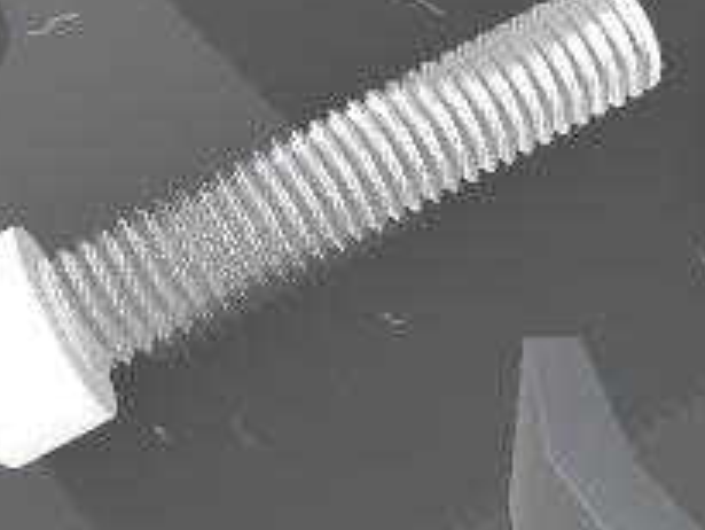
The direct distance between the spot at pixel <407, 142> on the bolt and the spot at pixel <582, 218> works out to 4cm.
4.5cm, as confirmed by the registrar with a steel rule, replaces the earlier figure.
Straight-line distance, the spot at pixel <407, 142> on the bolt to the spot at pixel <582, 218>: 4.5cm.
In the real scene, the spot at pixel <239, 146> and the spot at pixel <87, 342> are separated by 4.9cm, point to point.
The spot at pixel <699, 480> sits 21.6cm from the camera.
